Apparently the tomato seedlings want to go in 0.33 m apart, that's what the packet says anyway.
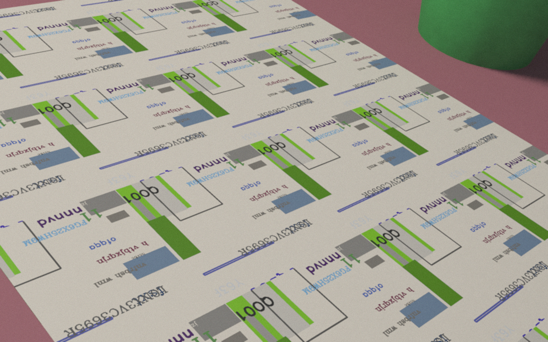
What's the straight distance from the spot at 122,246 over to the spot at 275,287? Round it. It comes to 0.05 m.
